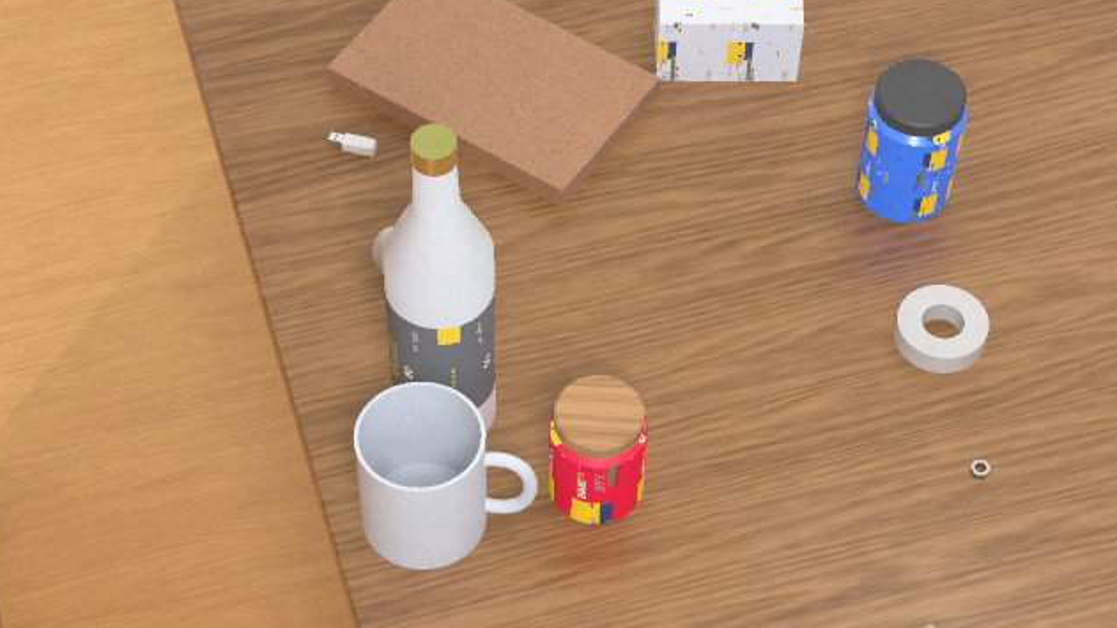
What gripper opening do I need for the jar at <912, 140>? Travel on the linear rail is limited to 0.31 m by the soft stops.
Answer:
0.07 m
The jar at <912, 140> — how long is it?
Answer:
0.13 m
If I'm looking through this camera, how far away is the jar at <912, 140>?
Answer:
1.86 m
